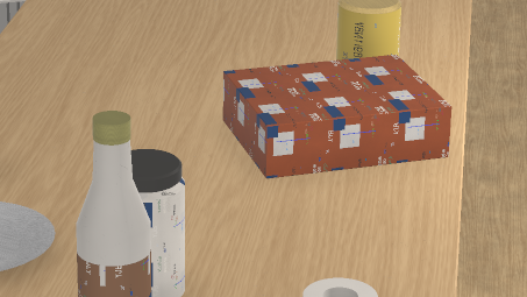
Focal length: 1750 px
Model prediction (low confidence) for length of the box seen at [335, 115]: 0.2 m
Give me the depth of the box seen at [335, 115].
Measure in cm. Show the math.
True size ≈ 25.2 cm
Opposite edges: (226, 126), (449, 105)
Apparent size = √((449 − 226)² + (126 − 105)²) = 224 px
Depth = focal length × true size ÷ apparent size = 1750 × 25.2 ÷ 224 = 196.9 cm
